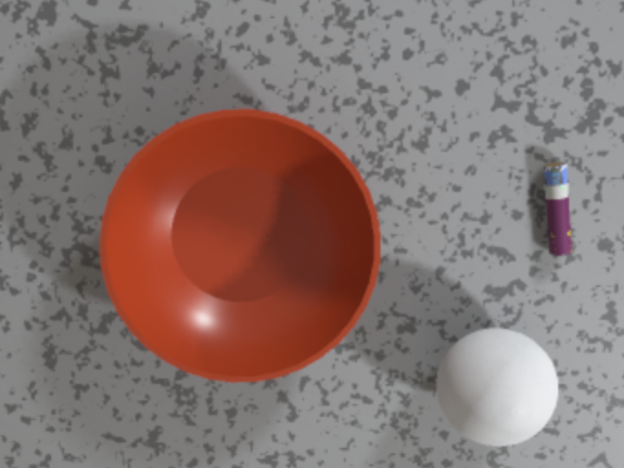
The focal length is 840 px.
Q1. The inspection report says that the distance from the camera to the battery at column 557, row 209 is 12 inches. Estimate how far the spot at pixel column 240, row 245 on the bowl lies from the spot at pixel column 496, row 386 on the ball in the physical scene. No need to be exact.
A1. It comes to 4 inches.

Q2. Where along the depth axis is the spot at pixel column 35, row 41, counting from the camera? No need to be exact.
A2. It's 11 inches away.

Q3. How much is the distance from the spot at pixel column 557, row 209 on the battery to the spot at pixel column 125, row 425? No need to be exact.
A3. I get 7 inches.

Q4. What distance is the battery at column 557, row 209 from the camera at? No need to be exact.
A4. It's 12 inches away.

